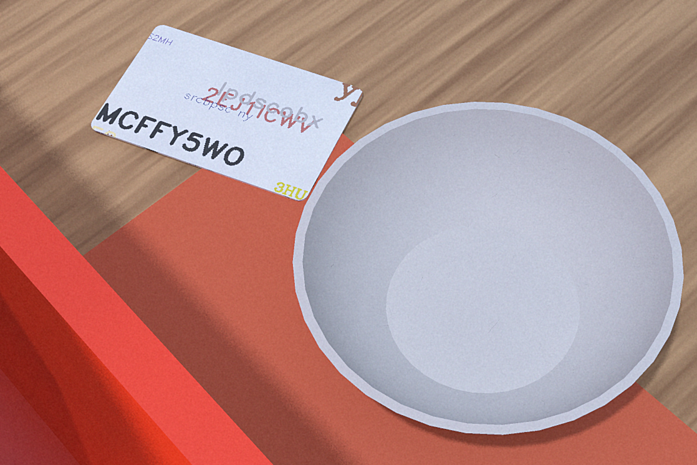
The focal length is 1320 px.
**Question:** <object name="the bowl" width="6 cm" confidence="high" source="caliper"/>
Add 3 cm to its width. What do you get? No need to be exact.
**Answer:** 9 cm

